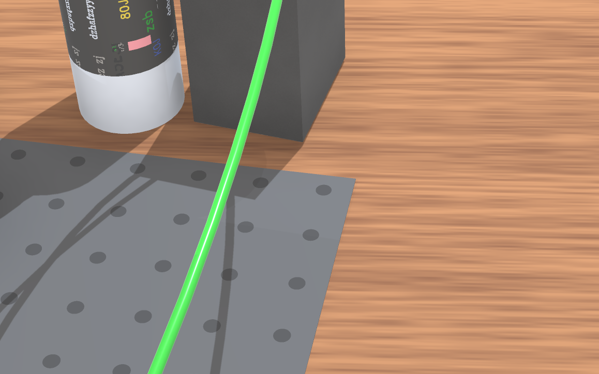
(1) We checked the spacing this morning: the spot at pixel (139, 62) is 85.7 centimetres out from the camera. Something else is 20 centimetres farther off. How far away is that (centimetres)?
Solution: 105.7 centimetres
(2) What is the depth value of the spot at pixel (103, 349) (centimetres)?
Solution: 75.2 centimetres
